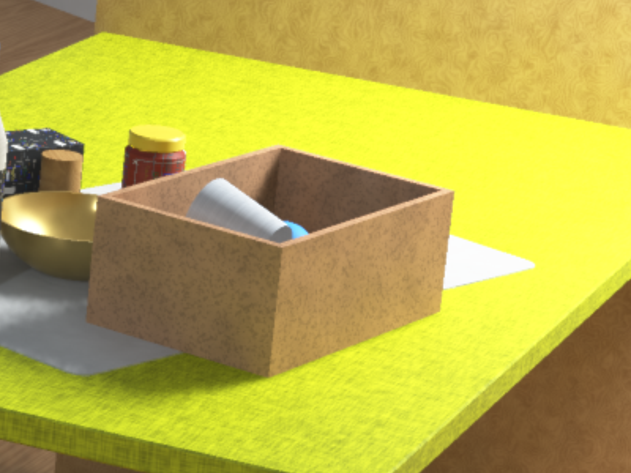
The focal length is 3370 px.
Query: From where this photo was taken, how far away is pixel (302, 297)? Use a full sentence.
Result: The depth of pixel (302, 297) is 9.8 ft.
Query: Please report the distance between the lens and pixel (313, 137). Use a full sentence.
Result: The camera is separated from pixel (313, 137) by 12.5 ft.
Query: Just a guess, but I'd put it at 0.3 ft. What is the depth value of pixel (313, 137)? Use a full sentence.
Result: The distance between the lens and pixel (313, 137) is 12.5 ft.
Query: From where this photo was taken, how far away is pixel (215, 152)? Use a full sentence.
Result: Seen from the camera, pixel (215, 152) lies at a depth of 12.2 ft.
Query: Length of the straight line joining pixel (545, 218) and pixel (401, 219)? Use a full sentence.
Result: Taking depth into account, pixel (545, 218) and pixel (401, 219) are 1.7 ft apart.
